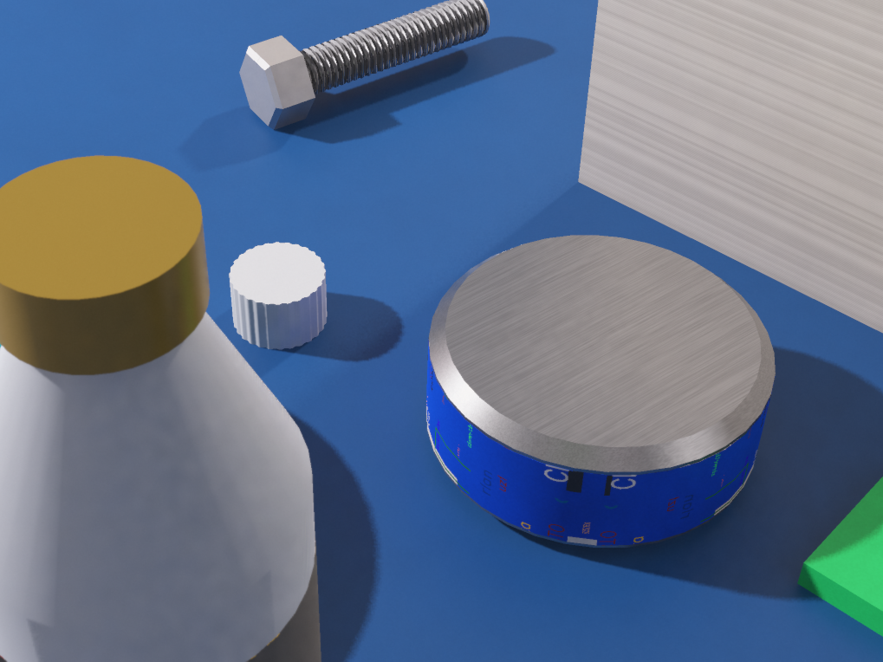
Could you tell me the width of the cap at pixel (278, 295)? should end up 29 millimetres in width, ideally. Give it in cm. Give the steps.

Distance ≈ 41.2 cm
Edge pixels: (231, 298), (325, 294)
Size in pixels = √((325 - 231)² + (298 - 294)²) = 94 px
Focal length ≈ 1490 px
Actual size = distance × size in pixels / focal length = 41.2 × 94 / 1490 = 2.6 cm
